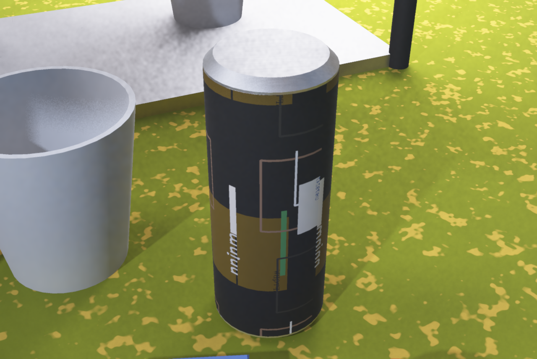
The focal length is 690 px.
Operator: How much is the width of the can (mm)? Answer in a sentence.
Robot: My estimate is 51 millimetres.
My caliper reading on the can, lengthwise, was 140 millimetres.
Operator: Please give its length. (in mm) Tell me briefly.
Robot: 140 millimetres end to end.
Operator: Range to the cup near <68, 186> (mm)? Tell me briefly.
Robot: Depth: 305 millimetres.
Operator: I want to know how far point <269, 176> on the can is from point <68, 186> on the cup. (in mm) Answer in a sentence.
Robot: It comes to 96 millimetres.
